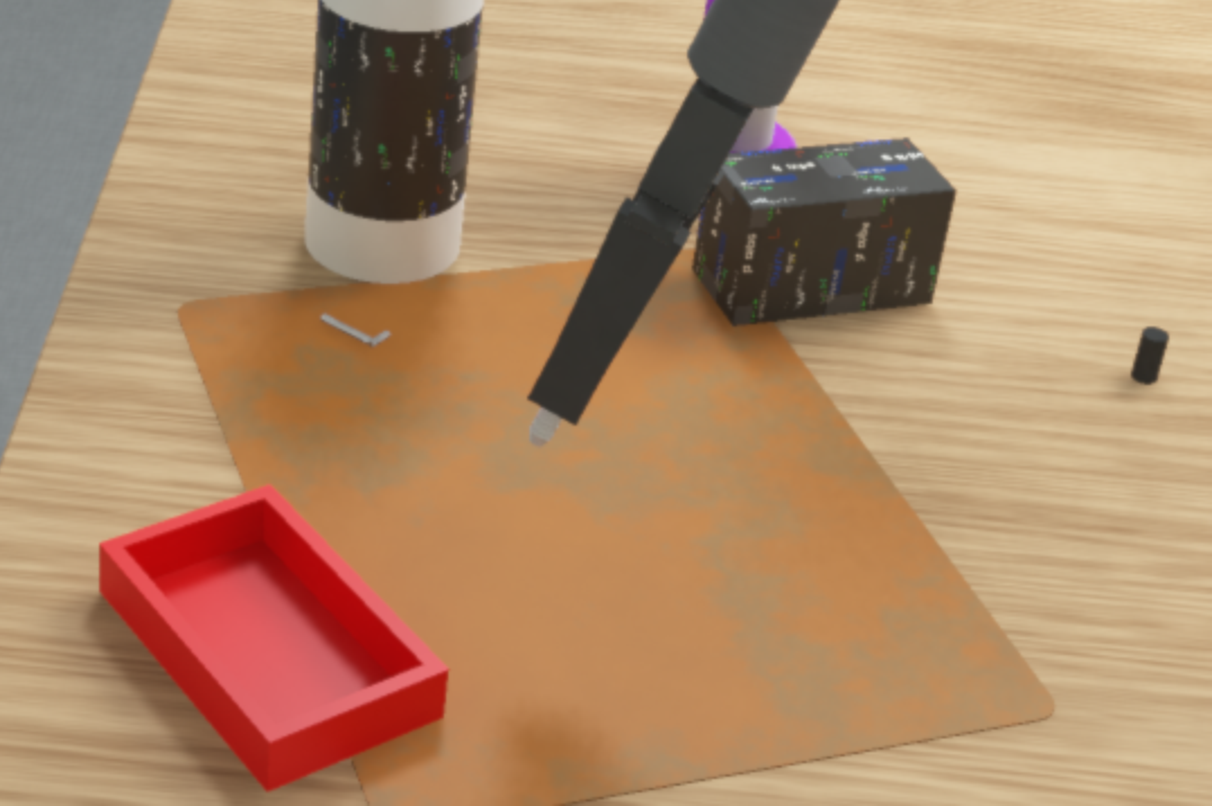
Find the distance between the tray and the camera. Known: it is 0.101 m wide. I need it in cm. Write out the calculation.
Real size = 10.1 cm (from the question)
Edge pixels: (189, 699), (348, 566)
Apparent size = sqrt((348 - 189)^2 + (699 - 566)^2) = 207 px
Focal length ≈ 2430 px
Distance from the camera = focal length * real size / apparent size = 2430 * 10.1 / 207 = 118.6 cm
